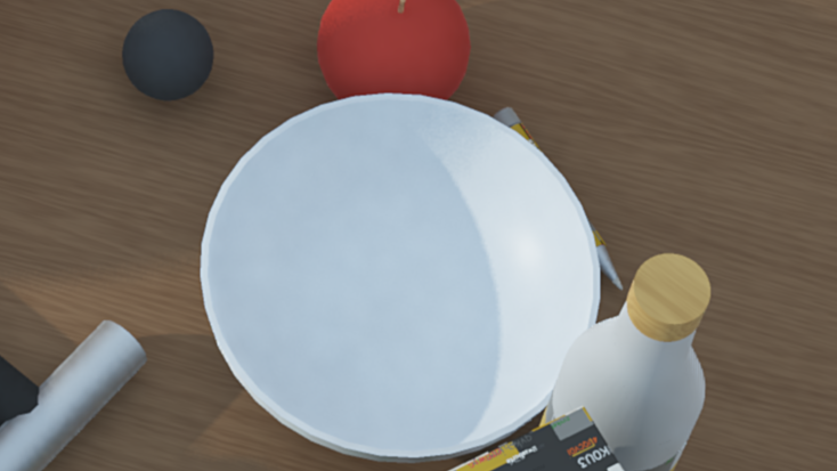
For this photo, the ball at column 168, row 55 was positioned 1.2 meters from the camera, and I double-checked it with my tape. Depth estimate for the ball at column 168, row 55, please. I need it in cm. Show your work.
Distance = 120.0 cm (from the question)
No estimate is needed, so the answer is 120.0 cm.
